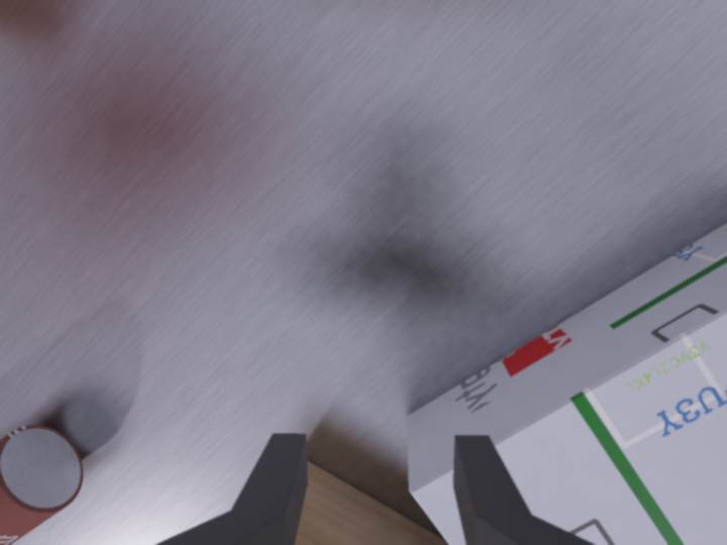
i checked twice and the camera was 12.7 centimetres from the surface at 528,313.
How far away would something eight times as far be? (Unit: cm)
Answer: 101.6 centimetres
